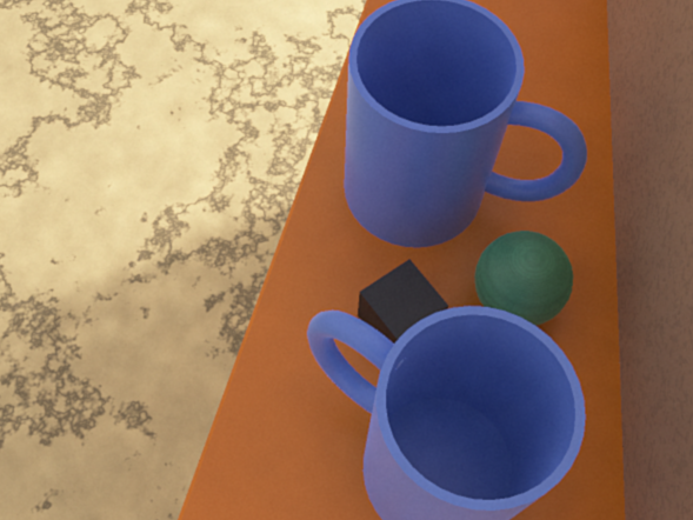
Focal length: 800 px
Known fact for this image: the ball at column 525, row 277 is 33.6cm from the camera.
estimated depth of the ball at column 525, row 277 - 33.6cm.
